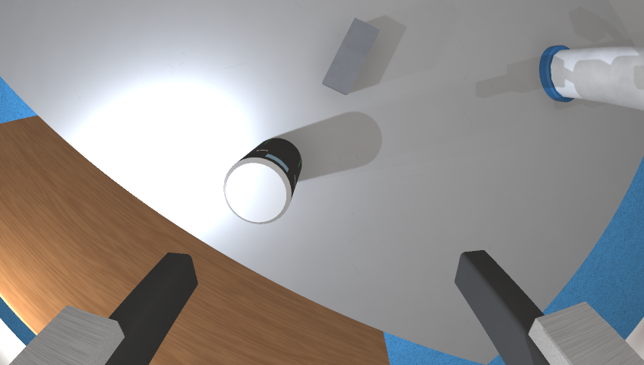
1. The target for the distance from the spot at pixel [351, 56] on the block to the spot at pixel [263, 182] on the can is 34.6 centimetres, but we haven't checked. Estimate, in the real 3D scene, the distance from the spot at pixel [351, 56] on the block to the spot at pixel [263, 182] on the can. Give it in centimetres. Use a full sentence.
Between the spot at pixel [351, 56] on the block and the spot at pixel [263, 182] on the can, the distance is 16.2 centimetres.
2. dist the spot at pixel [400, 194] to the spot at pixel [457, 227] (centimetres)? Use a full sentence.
The direct distance between the spot at pixel [400, 194] and the spot at pixel [457, 227] works out to 11.3 centimetres.
